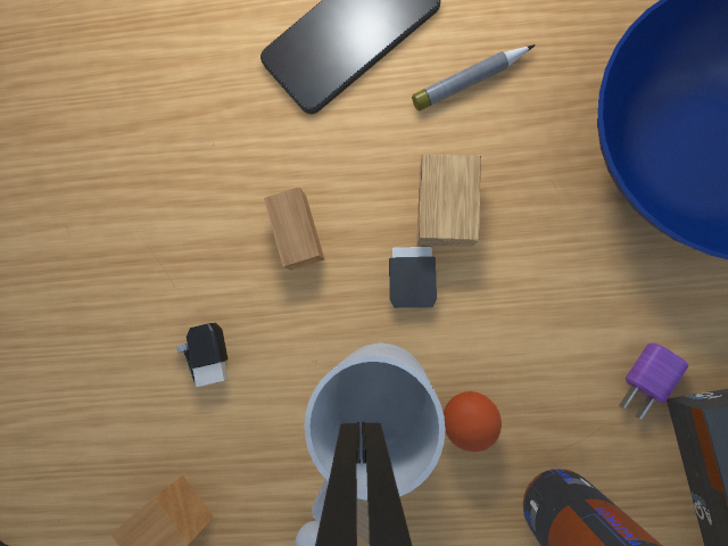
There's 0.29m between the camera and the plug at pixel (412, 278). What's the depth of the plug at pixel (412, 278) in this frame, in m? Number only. 0.29
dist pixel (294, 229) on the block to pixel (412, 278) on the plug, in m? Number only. 0.09
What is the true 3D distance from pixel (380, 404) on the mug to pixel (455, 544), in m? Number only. 0.1
